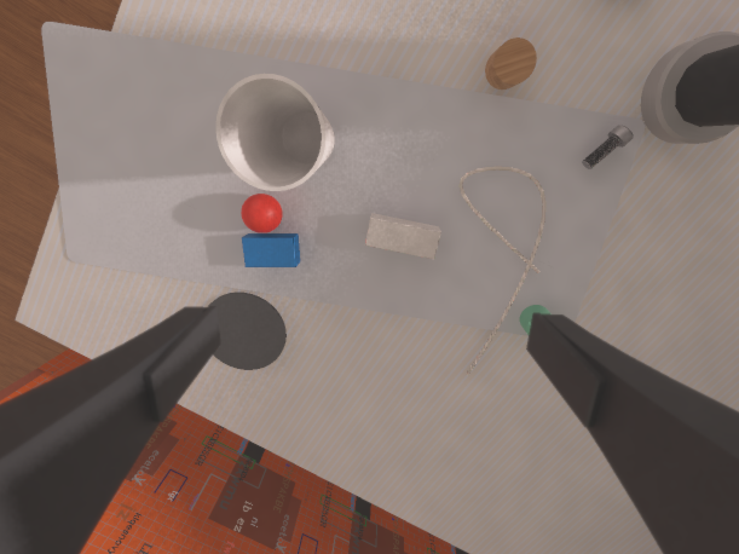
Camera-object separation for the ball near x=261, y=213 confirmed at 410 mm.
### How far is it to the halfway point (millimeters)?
205 mm

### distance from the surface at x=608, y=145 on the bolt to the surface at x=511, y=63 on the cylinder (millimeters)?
146 mm

